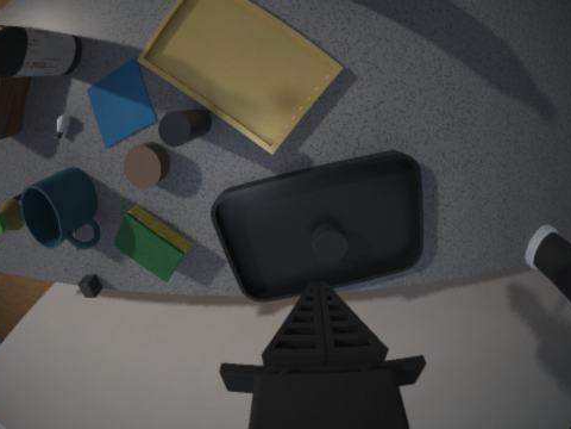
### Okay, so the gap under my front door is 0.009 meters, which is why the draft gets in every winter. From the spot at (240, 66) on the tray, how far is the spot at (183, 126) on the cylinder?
roughly 0.098 meters

